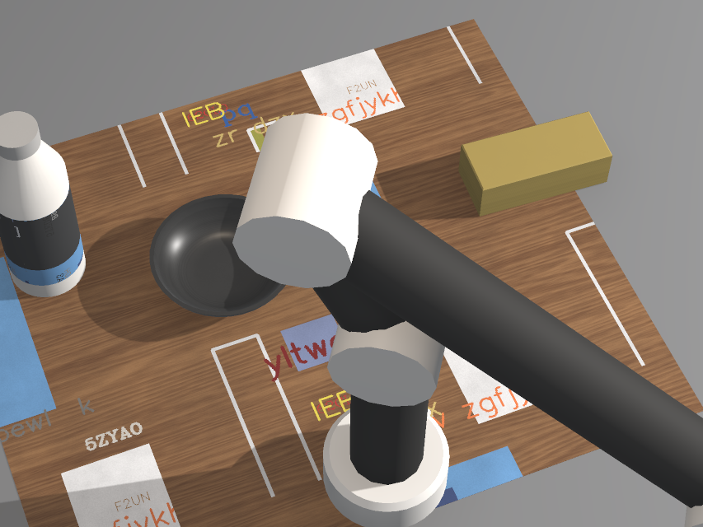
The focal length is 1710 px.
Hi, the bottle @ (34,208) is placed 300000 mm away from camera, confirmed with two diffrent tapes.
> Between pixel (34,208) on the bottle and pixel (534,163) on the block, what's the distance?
359 mm
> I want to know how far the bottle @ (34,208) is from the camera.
About 1113 mm, going by the photo. Is 300000 mm a typo?
